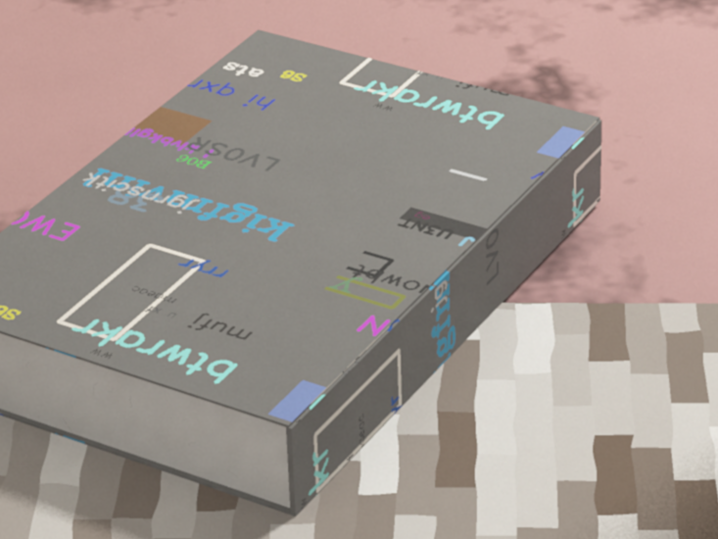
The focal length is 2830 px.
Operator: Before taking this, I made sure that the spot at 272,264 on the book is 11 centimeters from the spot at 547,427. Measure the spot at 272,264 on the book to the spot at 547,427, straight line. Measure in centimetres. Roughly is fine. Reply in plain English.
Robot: Between the spot at 272,264 on the book and the spot at 547,427, the distance is 11 centimeters.
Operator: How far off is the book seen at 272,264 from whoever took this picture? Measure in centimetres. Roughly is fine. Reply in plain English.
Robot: The range from the camera to the book seen at 272,264 is 97 centimeters.
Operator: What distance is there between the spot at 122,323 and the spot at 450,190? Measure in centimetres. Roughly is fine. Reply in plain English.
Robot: Measured point to point, the spot at 122,323 and the spot at 450,190 are 14 centimeters apart.
